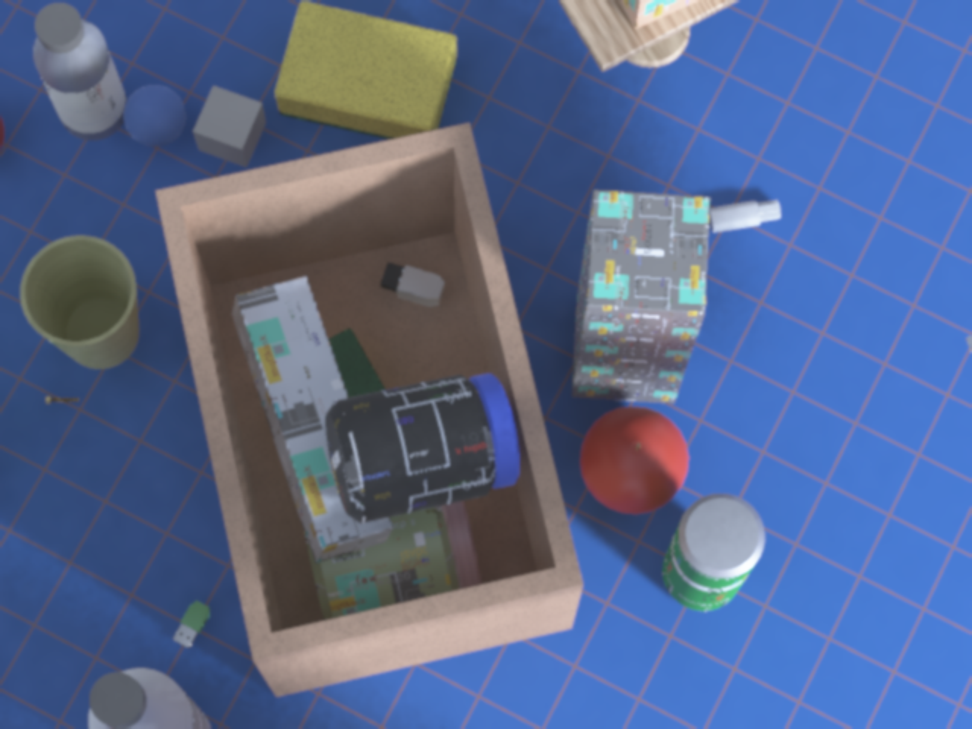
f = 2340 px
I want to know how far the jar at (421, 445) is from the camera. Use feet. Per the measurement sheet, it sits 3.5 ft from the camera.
3.5 ft.
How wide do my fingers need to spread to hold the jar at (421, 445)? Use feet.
0.2 ft.
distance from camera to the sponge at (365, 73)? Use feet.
4.1 ft.
